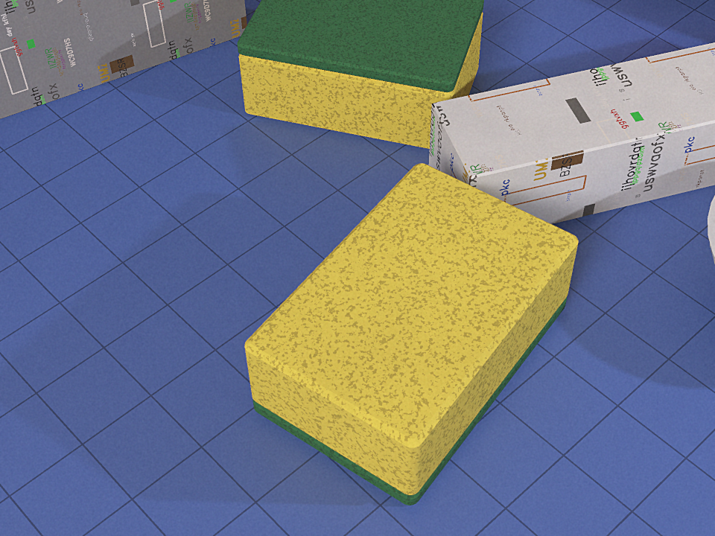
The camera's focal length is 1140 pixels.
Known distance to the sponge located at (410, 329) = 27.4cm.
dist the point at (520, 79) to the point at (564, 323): 10.2cm
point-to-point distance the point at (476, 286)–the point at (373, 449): 4.9cm
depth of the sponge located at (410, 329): 27.4cm
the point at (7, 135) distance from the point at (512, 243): 17.1cm
